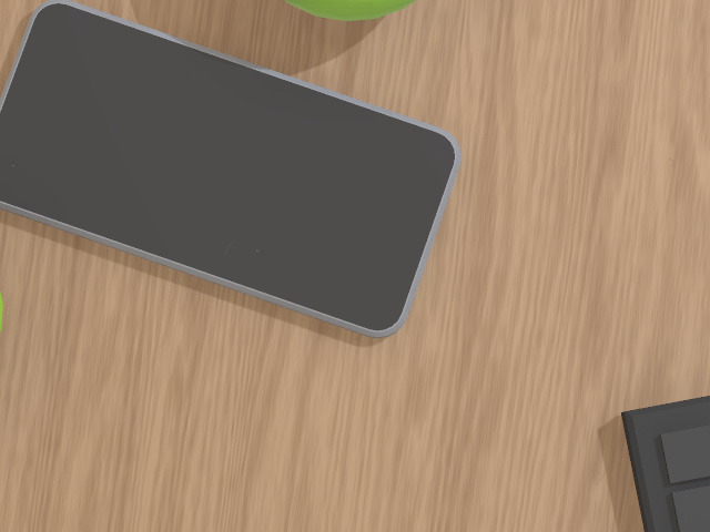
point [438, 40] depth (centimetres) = 81.7
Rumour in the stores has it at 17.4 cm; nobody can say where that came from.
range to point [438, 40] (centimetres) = 81.7
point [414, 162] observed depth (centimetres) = 80.4
